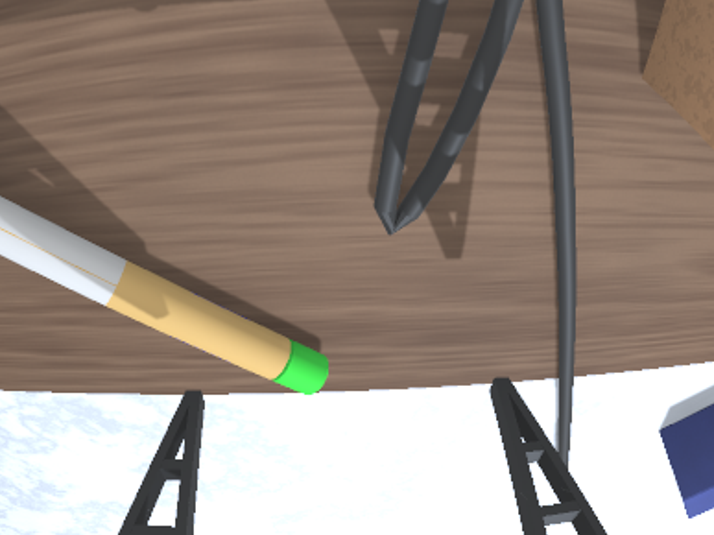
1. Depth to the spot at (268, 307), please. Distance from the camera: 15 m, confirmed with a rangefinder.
Roughly 15cm. The 15 m figure must have the wrong number or unit.
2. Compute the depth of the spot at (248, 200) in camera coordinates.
approx. 12.5cm
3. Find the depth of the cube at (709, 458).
approx. 19.9cm
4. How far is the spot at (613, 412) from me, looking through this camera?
approx. 20.6cm
